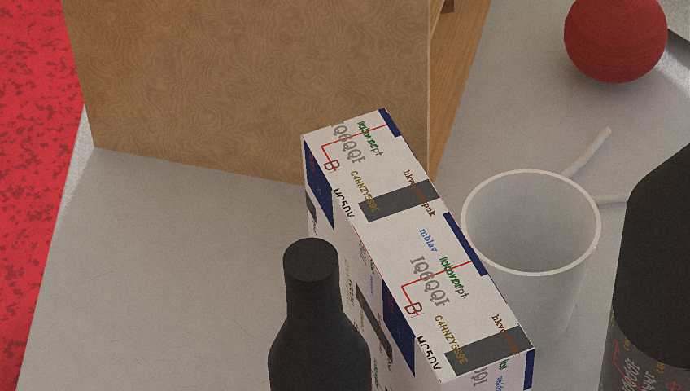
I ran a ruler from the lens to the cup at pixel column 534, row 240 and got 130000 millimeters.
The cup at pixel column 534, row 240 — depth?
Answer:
I think there's been a mix-up: it looks like 1076 millimeters, not 130000 millimeters.
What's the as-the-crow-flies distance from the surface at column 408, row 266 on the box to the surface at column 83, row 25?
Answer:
around 334 millimeters
